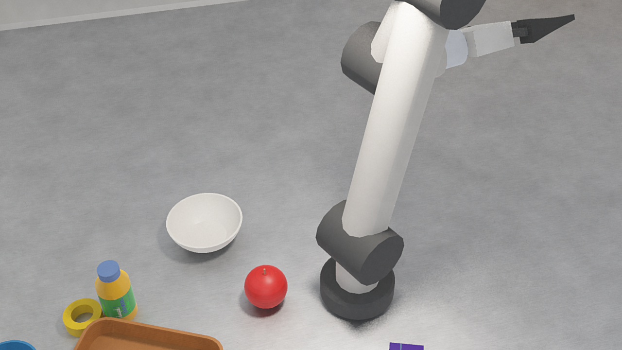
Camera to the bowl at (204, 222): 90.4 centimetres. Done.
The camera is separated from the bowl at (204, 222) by 90.4 centimetres.
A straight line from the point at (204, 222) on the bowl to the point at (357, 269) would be 25.1 centimetres long.
